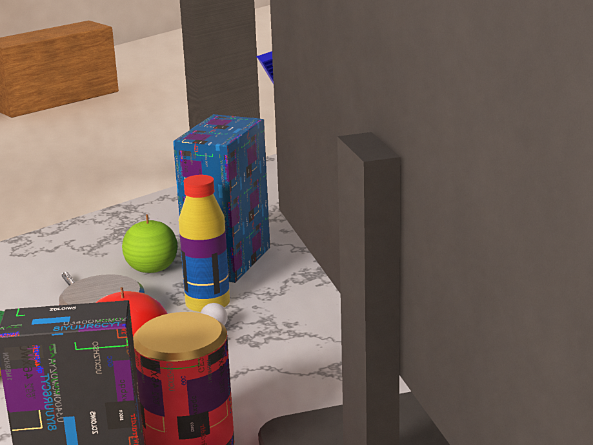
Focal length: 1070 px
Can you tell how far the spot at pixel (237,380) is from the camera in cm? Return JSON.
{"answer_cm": 97.9}

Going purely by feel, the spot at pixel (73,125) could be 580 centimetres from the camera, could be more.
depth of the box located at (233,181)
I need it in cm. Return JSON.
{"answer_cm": 112.8}

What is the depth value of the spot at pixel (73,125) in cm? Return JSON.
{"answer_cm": 368.9}

